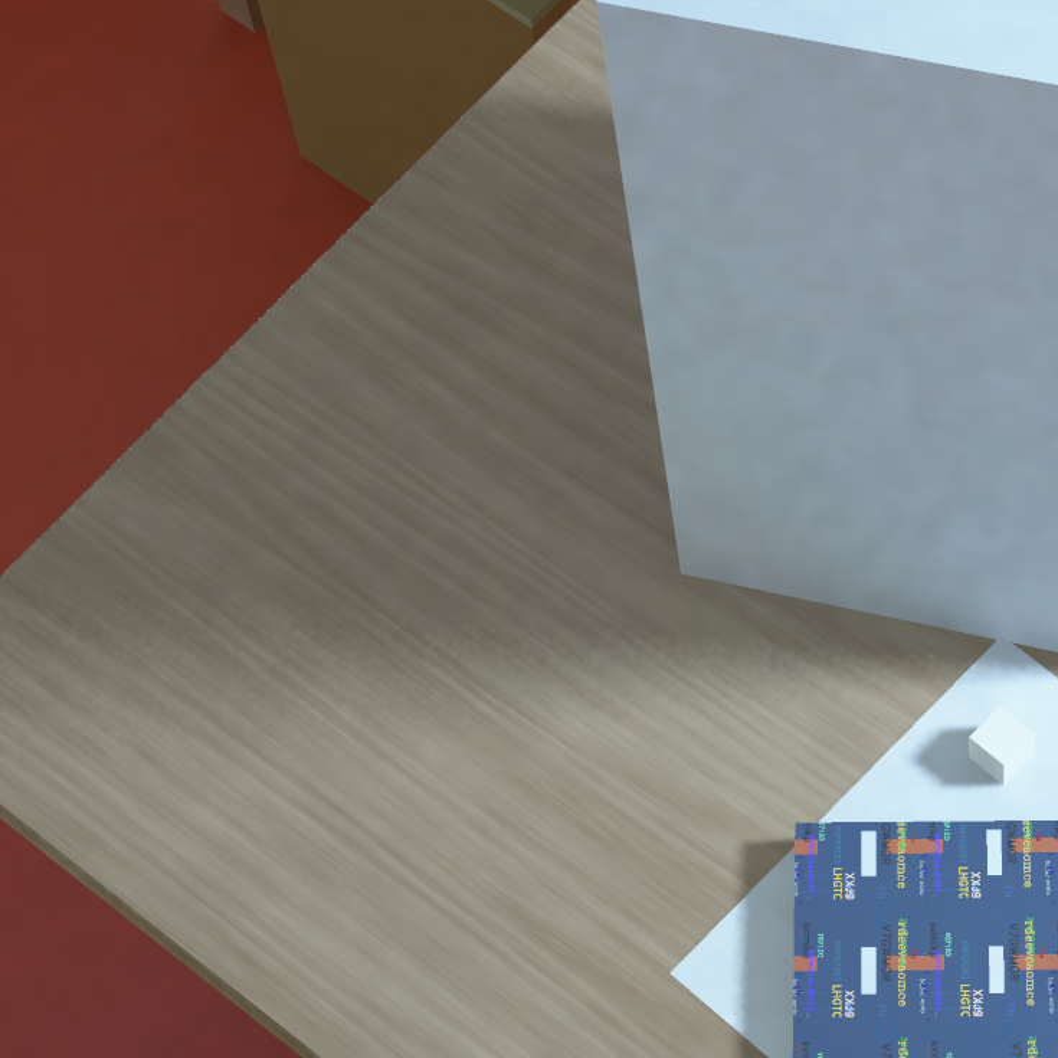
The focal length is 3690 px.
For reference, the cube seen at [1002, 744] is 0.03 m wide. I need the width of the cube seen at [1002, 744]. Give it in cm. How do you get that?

True size: about 3.0 cm (as stated)
No estimate is needed, so the answer is 3.0 cm.
